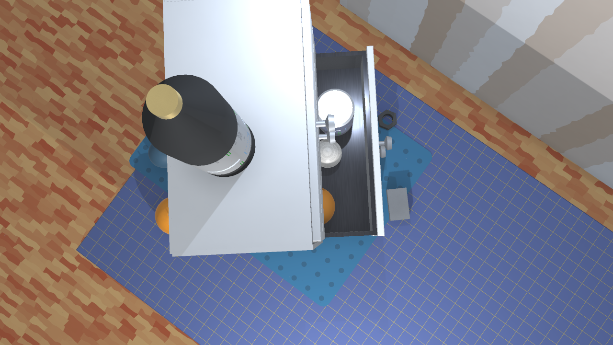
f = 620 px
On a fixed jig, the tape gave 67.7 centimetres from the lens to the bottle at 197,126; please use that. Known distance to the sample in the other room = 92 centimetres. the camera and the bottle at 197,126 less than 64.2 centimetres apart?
no
